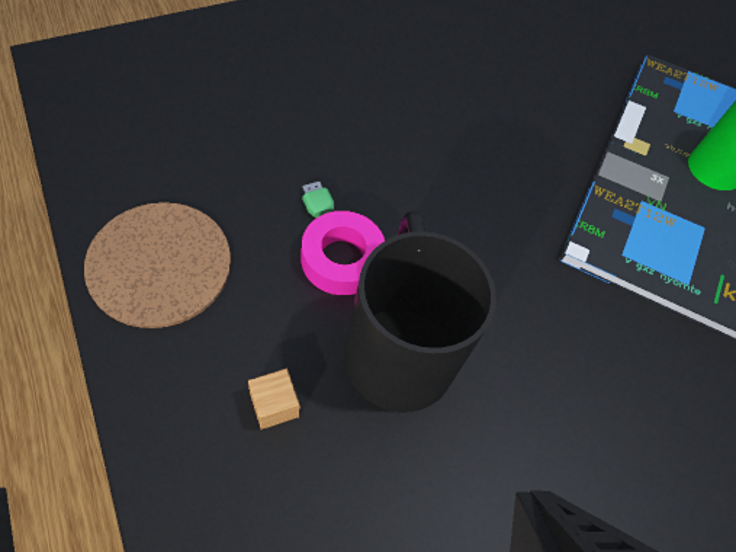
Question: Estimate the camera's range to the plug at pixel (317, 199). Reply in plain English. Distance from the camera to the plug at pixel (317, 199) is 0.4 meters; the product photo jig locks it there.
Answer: The plug at pixel (317, 199) has a depth from the camera of 0.4 meters.

